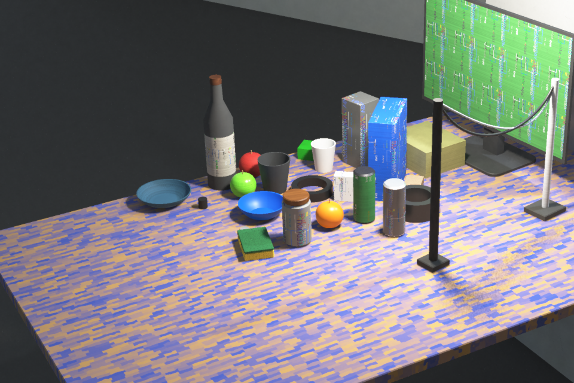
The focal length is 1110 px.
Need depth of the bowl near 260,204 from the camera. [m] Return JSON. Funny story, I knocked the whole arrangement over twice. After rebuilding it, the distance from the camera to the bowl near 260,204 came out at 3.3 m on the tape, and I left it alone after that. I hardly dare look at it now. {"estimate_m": 3.3}
